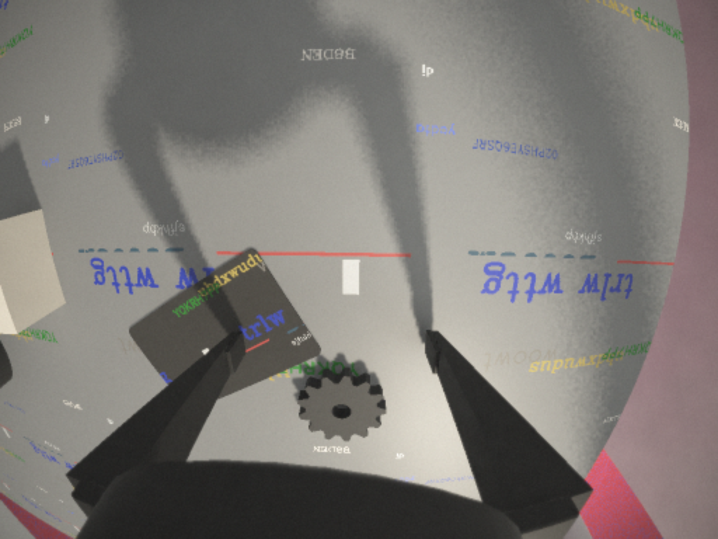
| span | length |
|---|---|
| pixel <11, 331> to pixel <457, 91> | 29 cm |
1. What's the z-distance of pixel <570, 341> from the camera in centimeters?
18.5
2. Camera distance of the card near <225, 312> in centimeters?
17.5
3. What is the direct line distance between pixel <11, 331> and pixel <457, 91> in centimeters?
29
